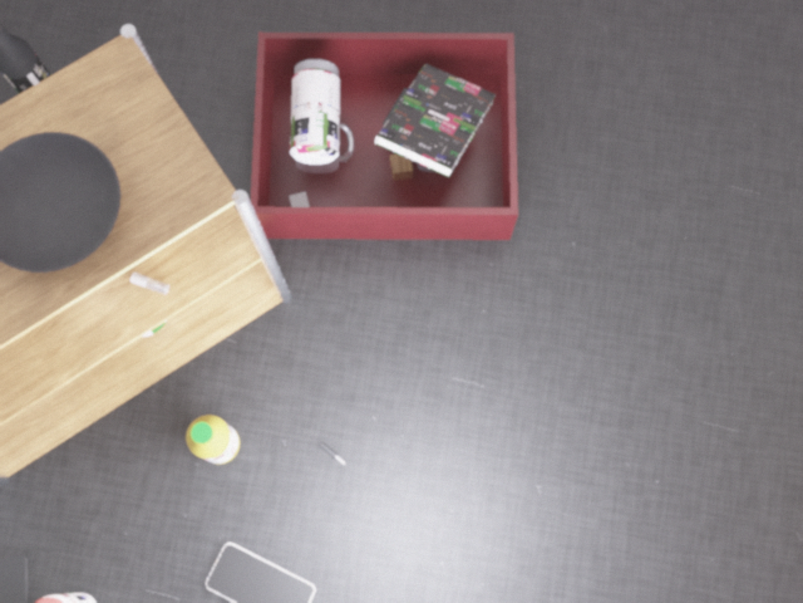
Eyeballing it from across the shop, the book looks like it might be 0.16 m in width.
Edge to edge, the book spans 0.12 m.
